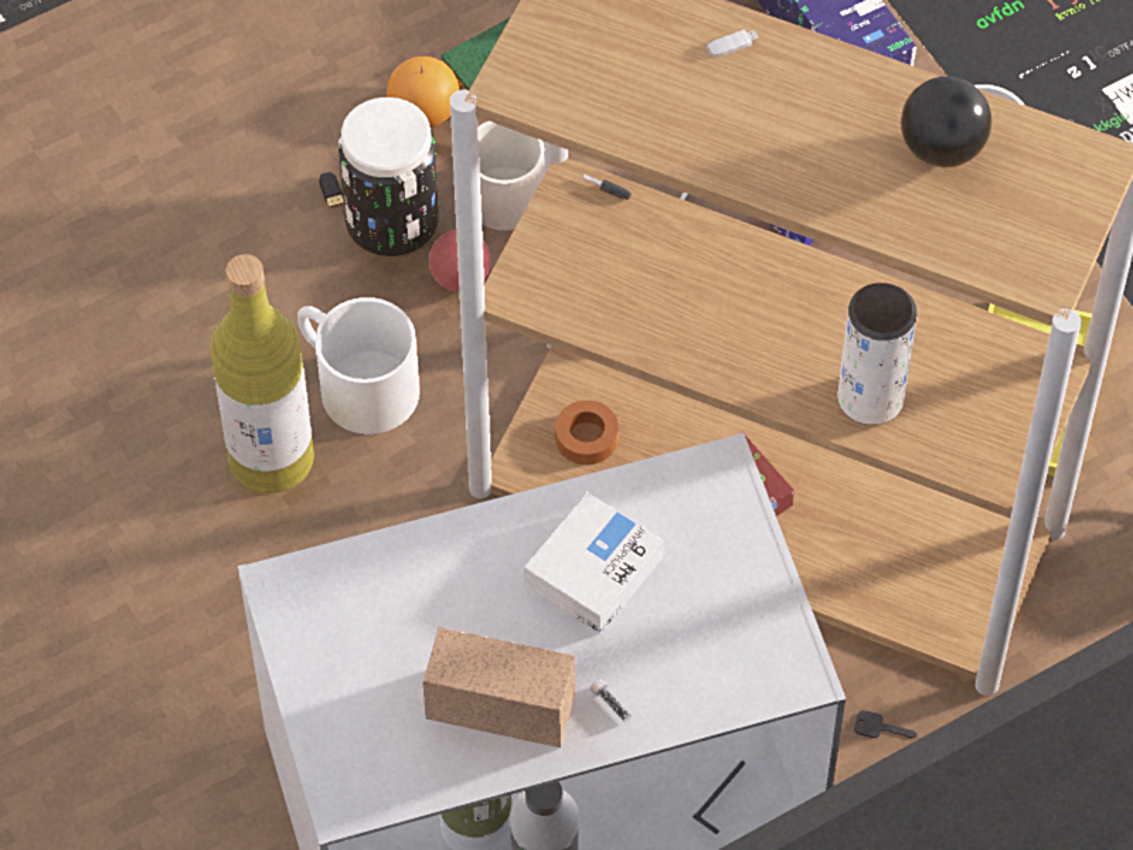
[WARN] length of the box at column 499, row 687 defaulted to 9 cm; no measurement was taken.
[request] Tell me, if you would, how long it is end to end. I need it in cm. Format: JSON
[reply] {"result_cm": 11}
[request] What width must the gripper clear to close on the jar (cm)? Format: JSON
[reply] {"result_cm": 8}
